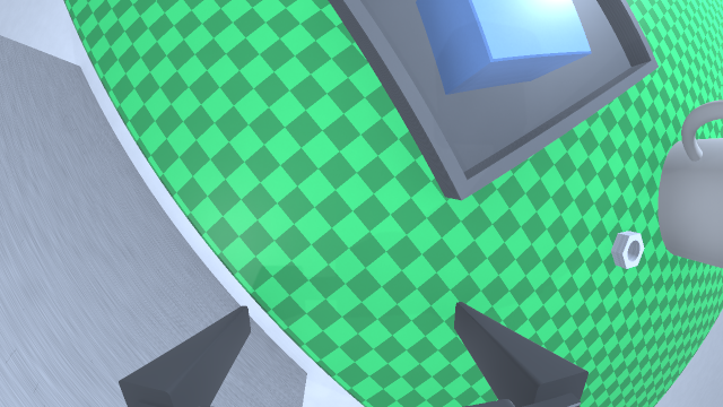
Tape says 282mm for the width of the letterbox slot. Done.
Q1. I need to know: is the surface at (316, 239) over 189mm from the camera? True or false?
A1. False

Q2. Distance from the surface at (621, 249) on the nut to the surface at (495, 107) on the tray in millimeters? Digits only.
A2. 109

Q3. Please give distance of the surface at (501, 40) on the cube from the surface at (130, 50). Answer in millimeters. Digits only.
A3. 165

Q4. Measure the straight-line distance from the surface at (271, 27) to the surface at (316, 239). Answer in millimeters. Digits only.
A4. 96

